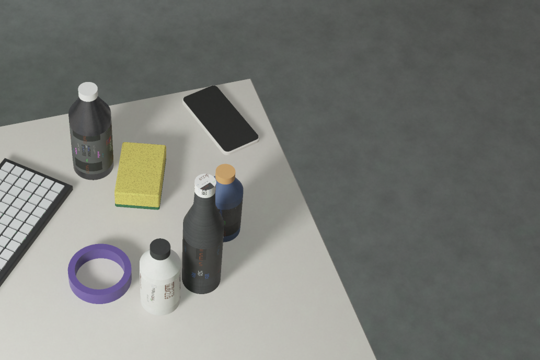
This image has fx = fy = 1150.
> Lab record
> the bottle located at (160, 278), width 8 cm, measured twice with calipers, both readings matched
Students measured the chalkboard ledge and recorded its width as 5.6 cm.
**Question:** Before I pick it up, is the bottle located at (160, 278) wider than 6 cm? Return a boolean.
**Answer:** true

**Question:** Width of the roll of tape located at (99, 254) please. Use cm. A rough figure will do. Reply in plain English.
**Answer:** 13 cm wide.

